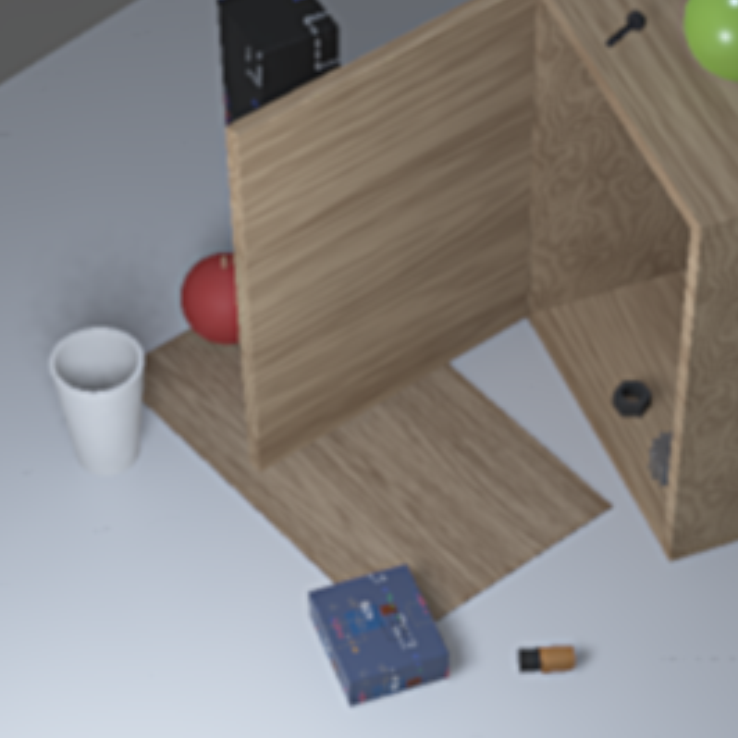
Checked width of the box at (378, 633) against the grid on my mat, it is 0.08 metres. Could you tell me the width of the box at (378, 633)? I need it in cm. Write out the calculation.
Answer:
Physical size = 8.0 cm (from the question)
So the width is 8.0 cm.
